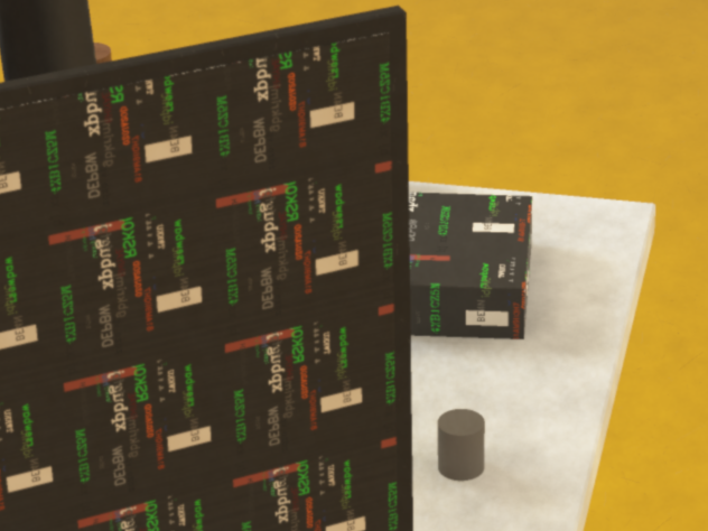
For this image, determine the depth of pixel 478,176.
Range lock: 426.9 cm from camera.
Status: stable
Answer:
426.9 cm
